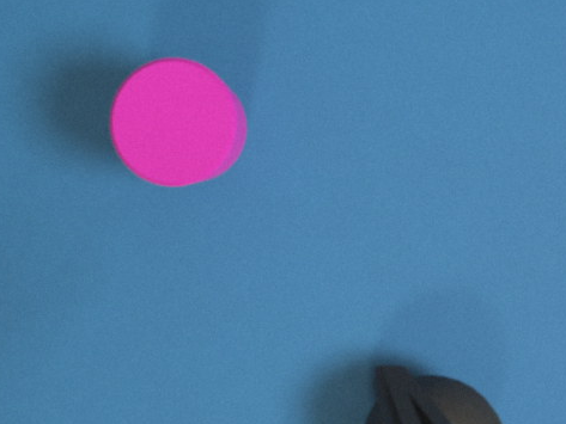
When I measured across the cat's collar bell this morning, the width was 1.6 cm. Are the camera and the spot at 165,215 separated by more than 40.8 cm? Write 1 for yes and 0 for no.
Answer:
0
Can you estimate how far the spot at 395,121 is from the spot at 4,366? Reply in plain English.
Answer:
Around 15.7 cm, point to point.
